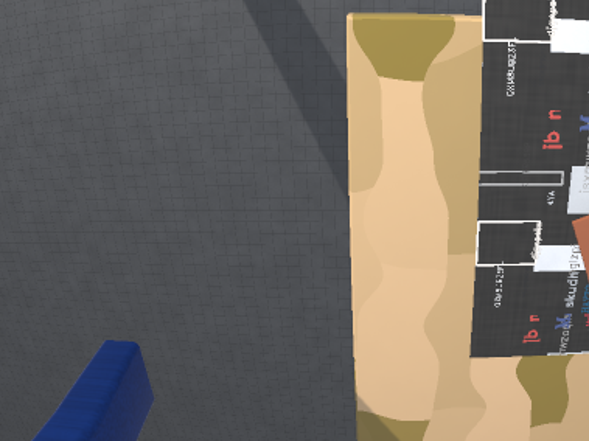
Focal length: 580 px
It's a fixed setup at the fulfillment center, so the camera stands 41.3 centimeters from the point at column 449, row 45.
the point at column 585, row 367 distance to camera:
51.5 centimeters
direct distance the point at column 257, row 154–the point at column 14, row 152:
73.8 centimeters
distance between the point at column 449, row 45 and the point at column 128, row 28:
113.9 centimeters
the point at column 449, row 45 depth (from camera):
41.3 centimeters
